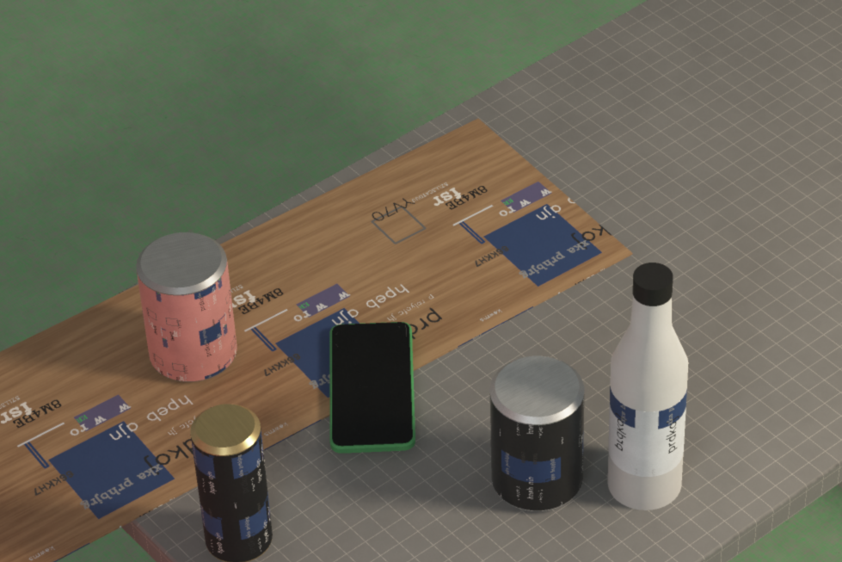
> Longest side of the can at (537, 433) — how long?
around 0.13 m
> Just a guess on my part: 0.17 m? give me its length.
About 0.13 m.
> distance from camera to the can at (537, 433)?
Maybe 2.04 m.
